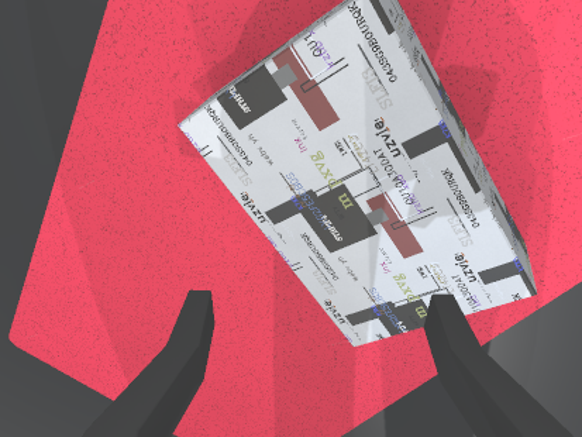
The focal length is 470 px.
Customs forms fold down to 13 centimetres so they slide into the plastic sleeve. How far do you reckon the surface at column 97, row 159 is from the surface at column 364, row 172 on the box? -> They're about 15.2 centimetres apart.
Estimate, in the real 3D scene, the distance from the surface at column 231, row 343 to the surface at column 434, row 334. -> approx 19.6 centimetres
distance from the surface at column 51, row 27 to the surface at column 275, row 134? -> Estimated: 12.4 centimetres.
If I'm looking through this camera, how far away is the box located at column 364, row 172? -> The box located at column 364, row 172 sits about 17.9 centimetres away.
